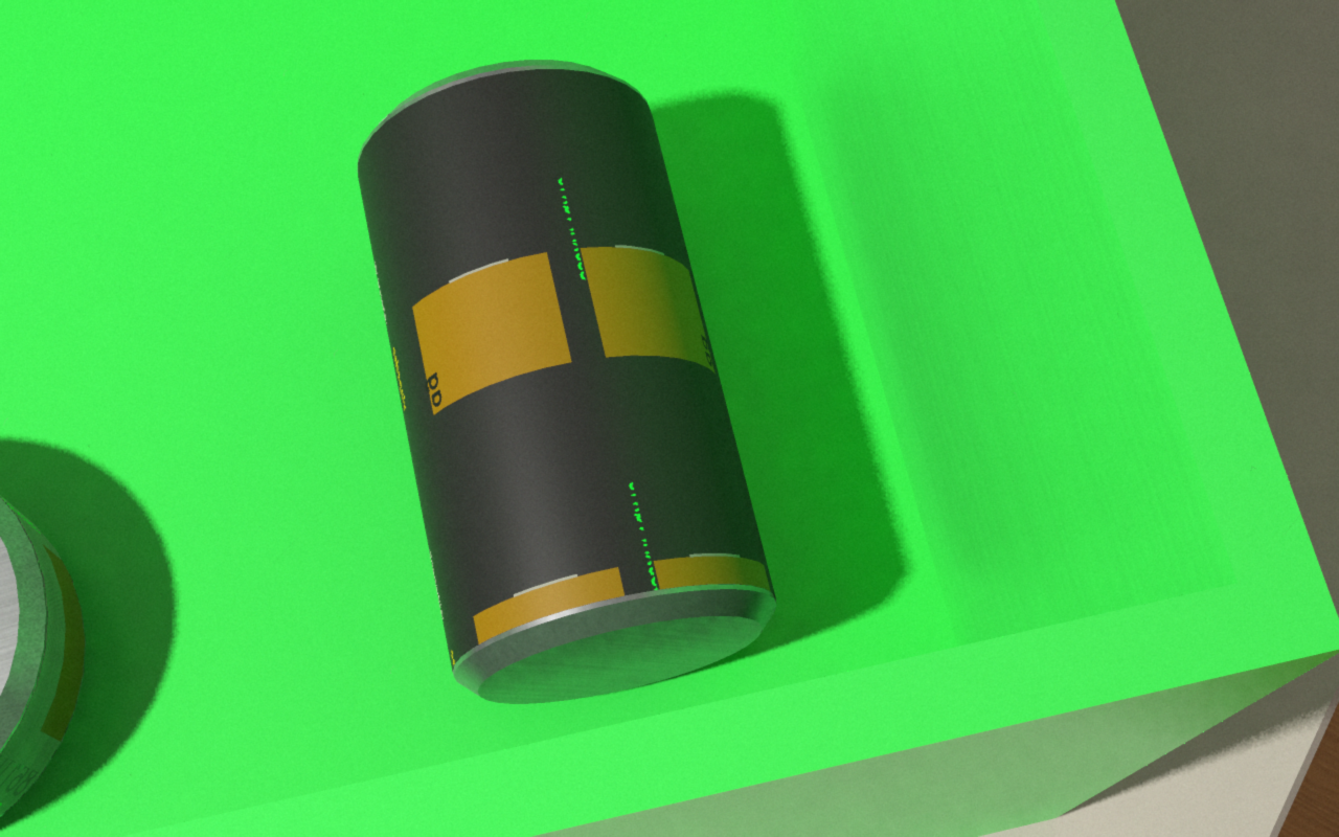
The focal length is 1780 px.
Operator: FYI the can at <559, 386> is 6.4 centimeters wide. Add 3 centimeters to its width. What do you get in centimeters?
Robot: 9.4 centimeters
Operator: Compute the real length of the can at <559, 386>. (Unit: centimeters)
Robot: 13.2 centimeters
